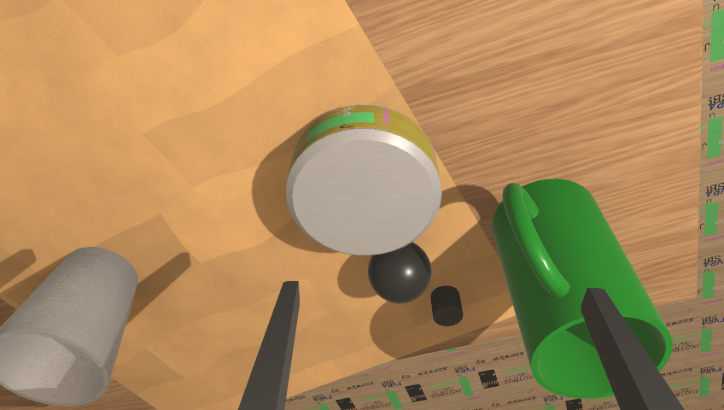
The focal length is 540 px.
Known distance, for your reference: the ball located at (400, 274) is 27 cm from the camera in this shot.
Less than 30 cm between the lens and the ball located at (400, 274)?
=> Yes.
